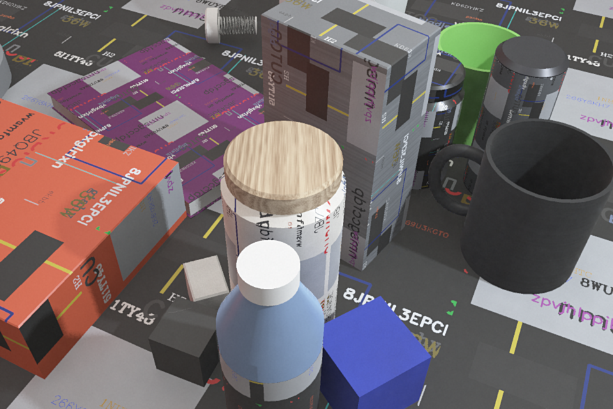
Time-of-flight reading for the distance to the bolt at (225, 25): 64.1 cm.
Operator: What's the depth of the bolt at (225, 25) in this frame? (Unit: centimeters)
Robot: 64.1
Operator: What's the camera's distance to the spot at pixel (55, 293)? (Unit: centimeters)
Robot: 36.7
